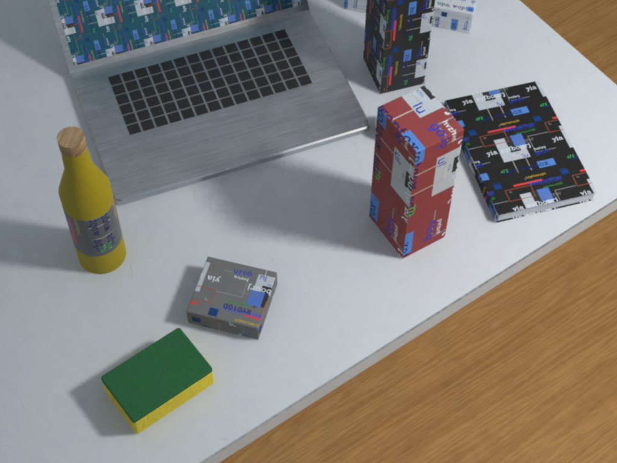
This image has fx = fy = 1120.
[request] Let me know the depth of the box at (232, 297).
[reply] Around 1.3 meters.
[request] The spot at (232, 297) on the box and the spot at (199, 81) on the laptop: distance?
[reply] Around 0.4 meters.
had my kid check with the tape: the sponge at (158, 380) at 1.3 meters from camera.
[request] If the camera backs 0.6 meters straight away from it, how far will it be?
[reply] 1.9 meters.
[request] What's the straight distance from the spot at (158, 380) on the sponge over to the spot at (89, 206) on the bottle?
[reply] Around 0.2 meters.
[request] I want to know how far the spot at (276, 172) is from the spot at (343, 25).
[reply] Around 0.3 meters.
